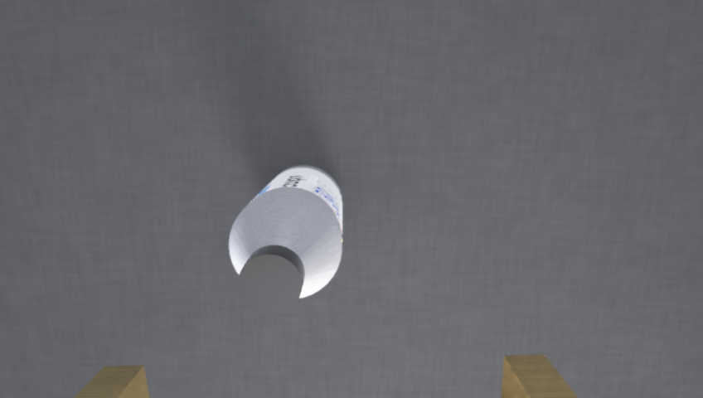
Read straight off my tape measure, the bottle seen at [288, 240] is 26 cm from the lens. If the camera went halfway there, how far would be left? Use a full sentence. It works out to 13 cm.
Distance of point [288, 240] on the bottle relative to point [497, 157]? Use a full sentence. The distance from point [288, 240] on the bottle to point [497, 157] is 28.7 cm.
